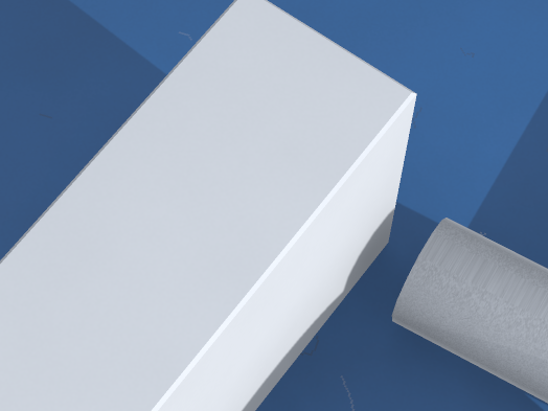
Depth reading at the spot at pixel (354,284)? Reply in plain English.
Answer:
It's roughly 38.9 cm from the lens.
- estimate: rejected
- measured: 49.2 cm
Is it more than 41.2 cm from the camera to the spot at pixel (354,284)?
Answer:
Yes.
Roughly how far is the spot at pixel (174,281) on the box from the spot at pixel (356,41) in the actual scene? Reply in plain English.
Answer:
Straight line: 16.4 cm.
